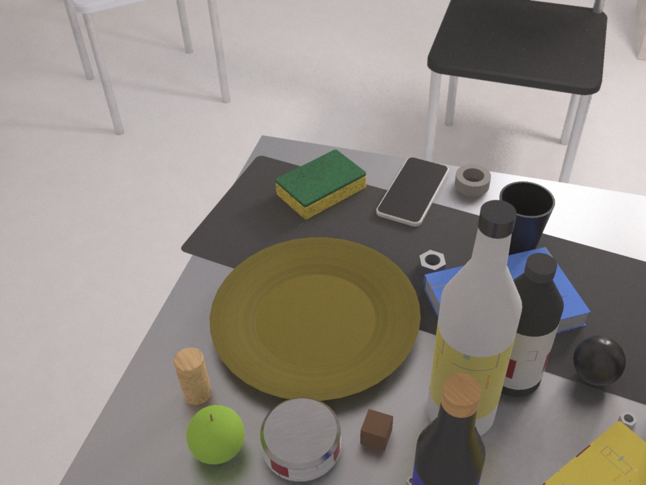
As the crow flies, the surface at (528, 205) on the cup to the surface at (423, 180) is 17.2 centimeters.
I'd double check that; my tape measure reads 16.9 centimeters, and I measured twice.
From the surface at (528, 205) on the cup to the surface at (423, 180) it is 16.9 centimeters.
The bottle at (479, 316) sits 64.3 centimeters from the camera.
